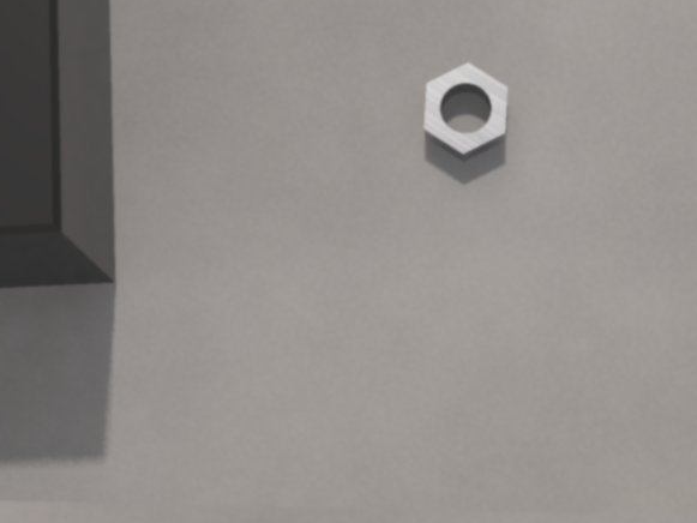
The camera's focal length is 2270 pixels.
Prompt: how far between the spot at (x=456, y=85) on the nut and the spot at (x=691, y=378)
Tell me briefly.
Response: 6 centimeters or so.

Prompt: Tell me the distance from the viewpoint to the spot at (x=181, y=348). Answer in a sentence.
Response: It's about 36 centimeters away.

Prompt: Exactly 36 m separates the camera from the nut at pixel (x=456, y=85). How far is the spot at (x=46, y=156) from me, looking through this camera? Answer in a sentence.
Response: The depth is 32 centimeters.

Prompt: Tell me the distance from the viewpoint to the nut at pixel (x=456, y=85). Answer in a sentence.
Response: About 36 centimeters, going by the photo. Is 36 m a typo?

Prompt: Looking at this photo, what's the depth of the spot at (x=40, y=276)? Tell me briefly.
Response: Around 35 centimeters.

